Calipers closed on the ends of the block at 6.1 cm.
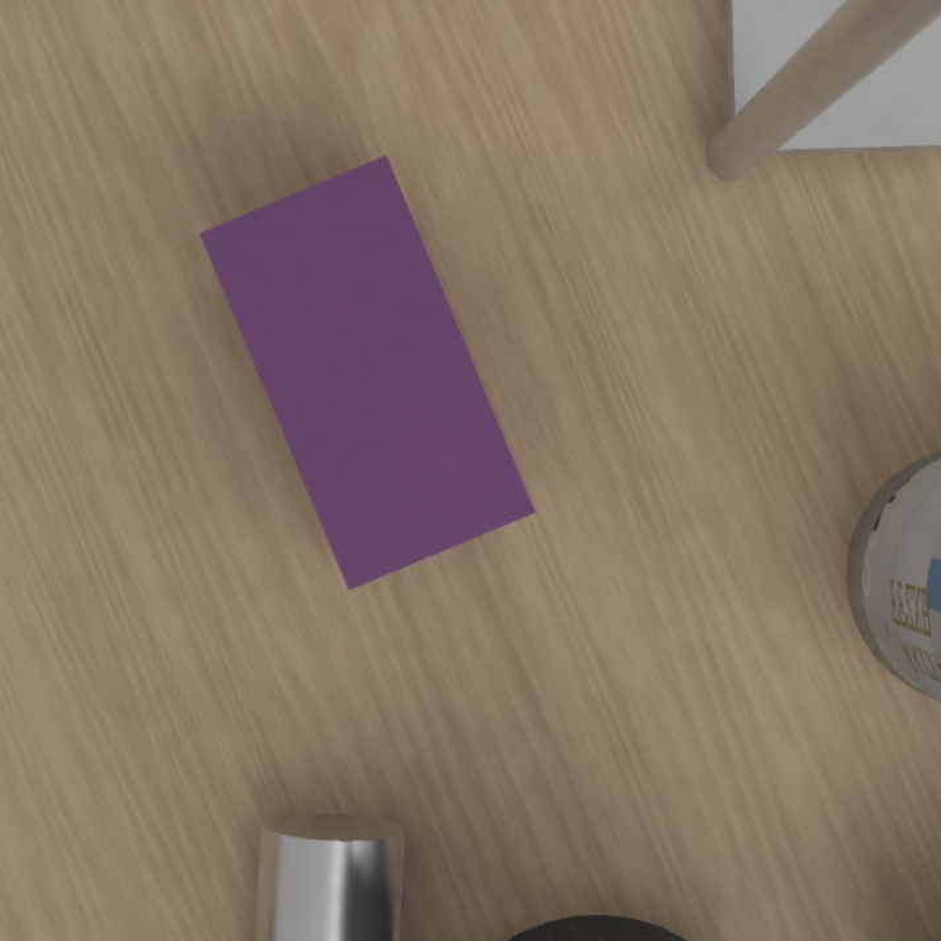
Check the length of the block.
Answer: The overall length of the block works out to 6.1 cm.
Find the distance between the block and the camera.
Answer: Measured from the camera, the block is 32.3 cm away.
